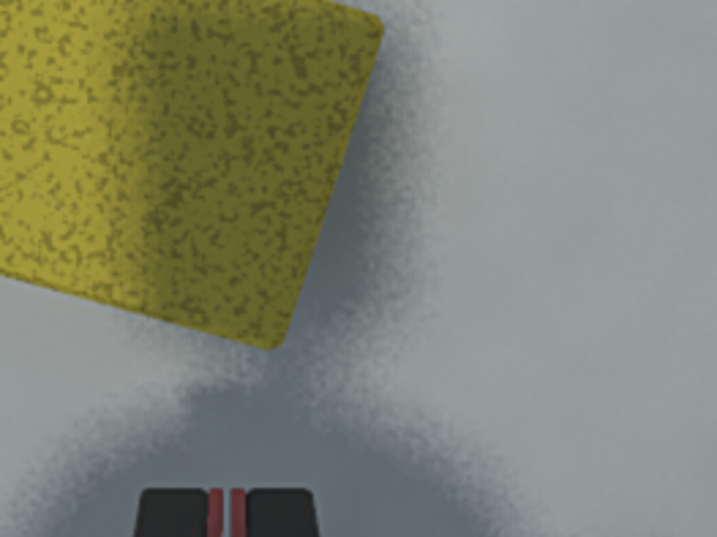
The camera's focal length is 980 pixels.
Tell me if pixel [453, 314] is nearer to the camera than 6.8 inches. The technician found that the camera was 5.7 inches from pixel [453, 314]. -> Yes.
